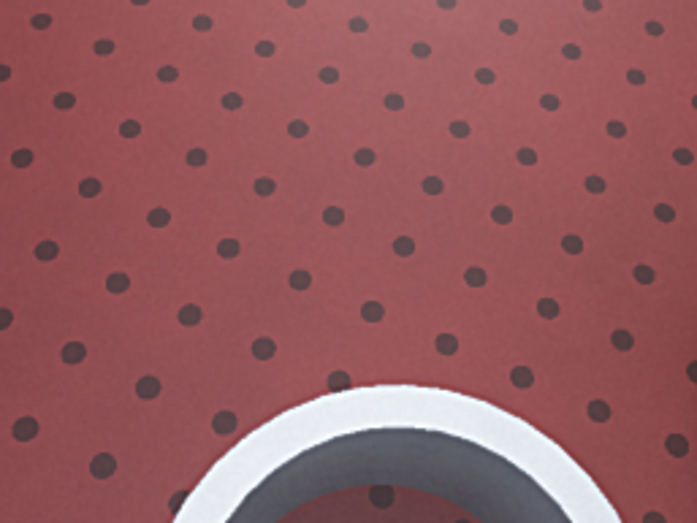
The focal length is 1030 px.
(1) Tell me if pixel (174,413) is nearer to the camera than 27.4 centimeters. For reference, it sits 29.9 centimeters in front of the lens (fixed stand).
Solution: No.
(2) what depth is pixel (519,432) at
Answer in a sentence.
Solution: The distance from the camera to pixel (519,432) is 24.2 centimeters.
